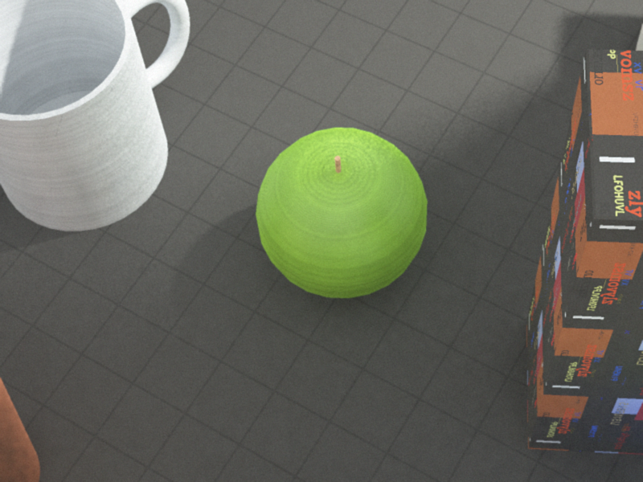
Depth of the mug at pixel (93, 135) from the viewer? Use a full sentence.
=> The distance from the camera to the mug at pixel (93, 135) is 0.557 meters.
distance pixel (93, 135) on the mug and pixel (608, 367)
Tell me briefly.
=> Straight-line distance, pixel (93, 135) on the mug to pixel (608, 367): 0.256 meters.
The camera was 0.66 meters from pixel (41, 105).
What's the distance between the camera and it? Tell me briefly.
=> The range from the camera to pixel (41, 105) is 0.66 meters.
